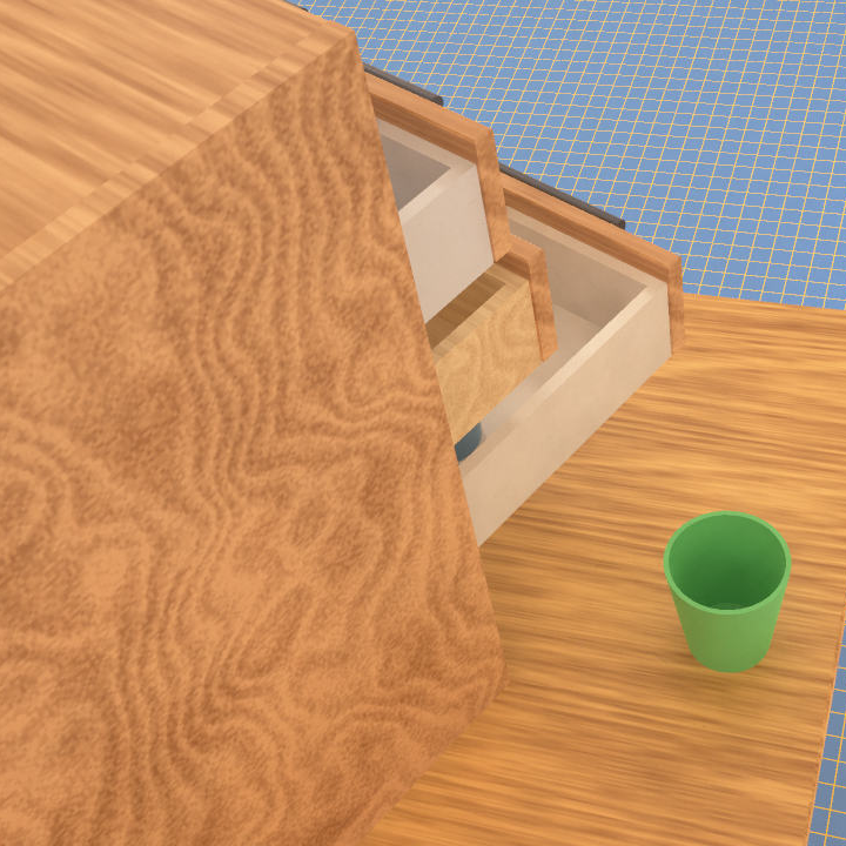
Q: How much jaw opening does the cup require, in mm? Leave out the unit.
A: 68
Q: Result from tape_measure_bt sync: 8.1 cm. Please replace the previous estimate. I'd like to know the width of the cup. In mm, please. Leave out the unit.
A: 81
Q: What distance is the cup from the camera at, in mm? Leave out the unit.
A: 1054
